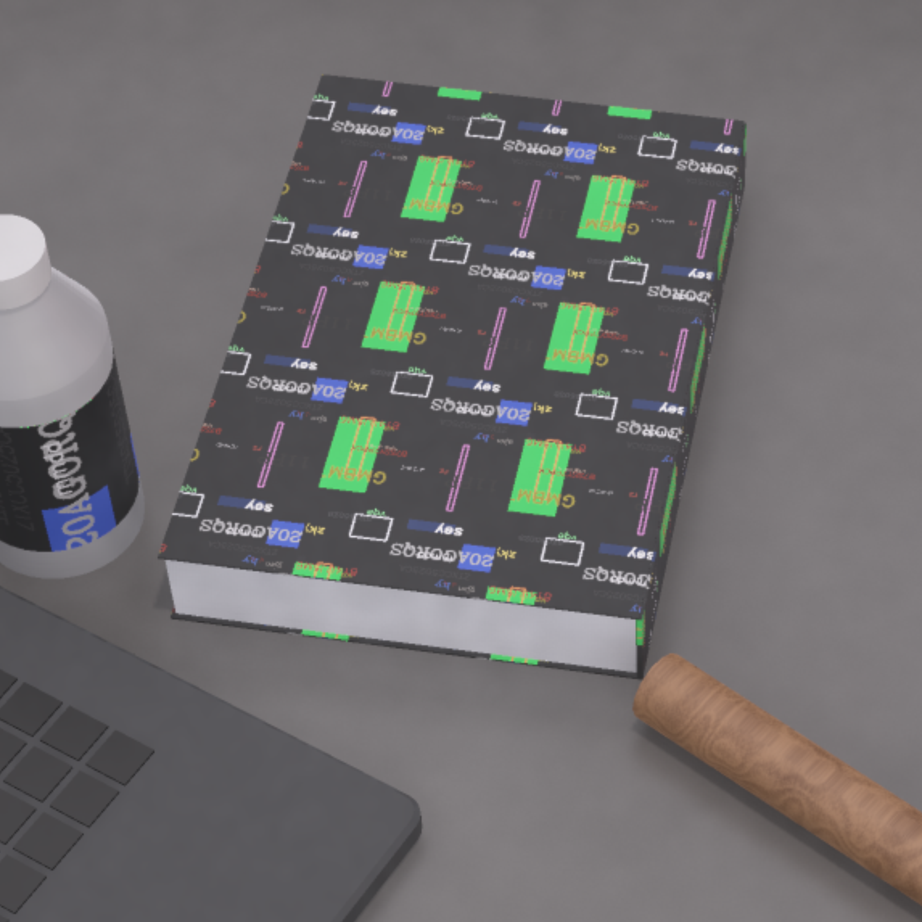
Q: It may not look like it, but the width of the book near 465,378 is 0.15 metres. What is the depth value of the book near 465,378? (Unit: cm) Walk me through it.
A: Physical size = 15.0 cm (as stated)
Edge pixels: (237, 324), (696, 419)
Size in pixels = sqrt((696 - 237)^2 + (419 - 324)^2) = 469 px
Focal length: about 3080 px
Depth = focal length * physical size / size in pixels = 3080 * 15.0 / 469 = 98.5 cm
